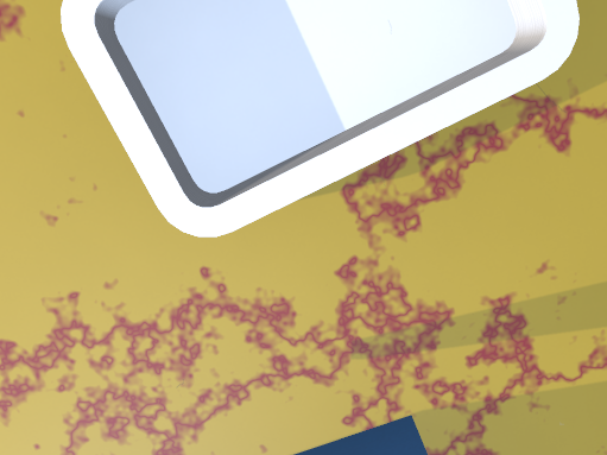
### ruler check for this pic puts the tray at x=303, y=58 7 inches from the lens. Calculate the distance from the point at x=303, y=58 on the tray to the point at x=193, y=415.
4.2 inches.

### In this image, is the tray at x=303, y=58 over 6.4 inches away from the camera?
Yep.

